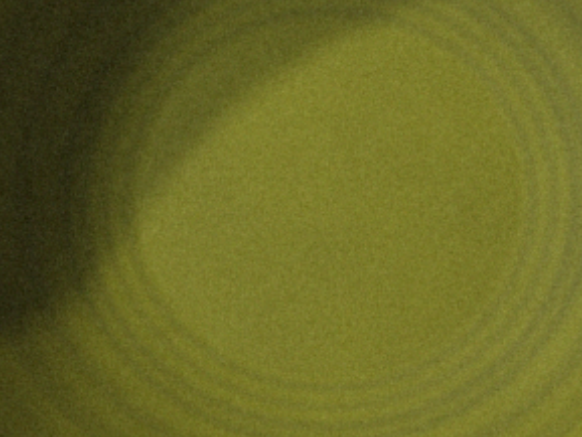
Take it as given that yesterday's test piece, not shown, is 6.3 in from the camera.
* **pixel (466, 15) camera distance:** 20.6 in
